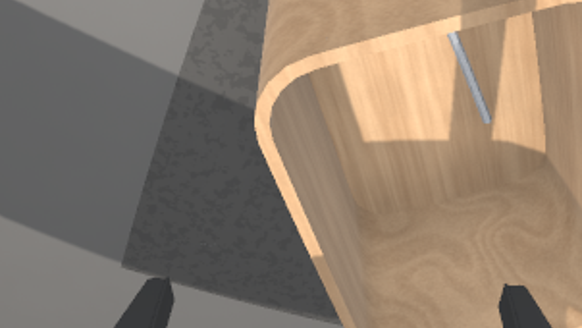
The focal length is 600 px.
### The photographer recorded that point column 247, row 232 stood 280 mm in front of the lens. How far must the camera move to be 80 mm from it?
200 mm

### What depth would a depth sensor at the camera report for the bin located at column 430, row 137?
242 mm

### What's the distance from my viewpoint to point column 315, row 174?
184 mm

